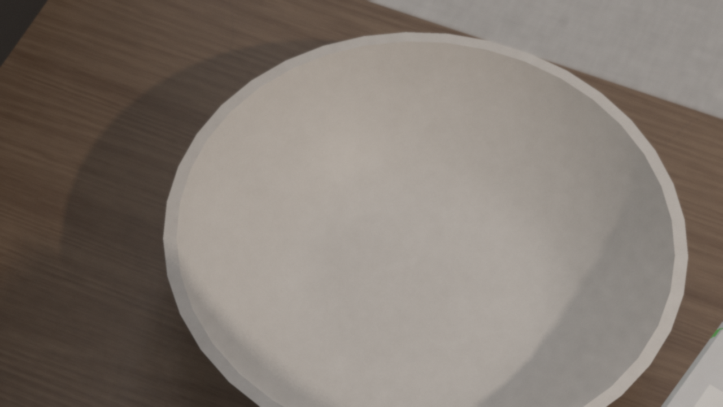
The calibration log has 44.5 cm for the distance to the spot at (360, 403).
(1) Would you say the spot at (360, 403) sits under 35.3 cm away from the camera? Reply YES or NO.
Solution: NO
